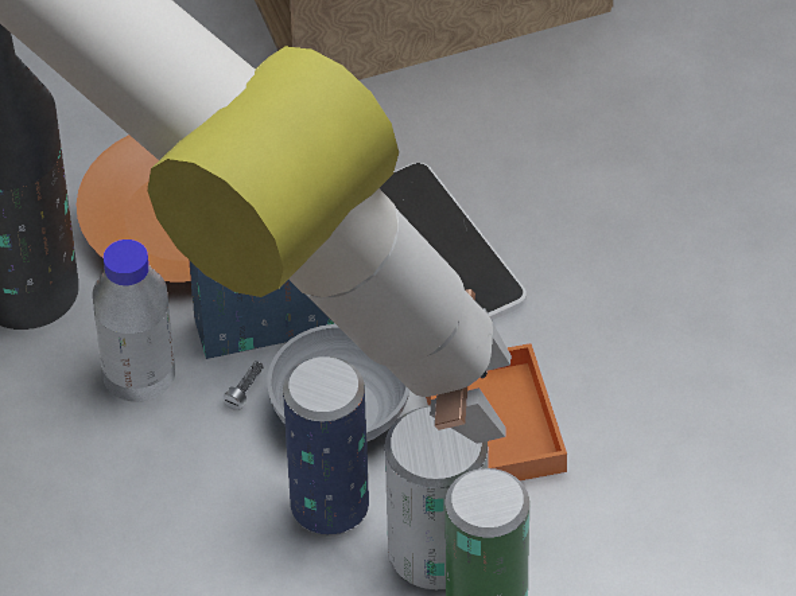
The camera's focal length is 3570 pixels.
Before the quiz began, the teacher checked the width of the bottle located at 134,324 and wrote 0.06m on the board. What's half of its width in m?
That comes to 0.03m.

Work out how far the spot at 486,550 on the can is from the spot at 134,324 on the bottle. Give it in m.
Straight line: 0.38m.

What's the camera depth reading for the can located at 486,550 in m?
The camera is 2.66m from the can located at 486,550.

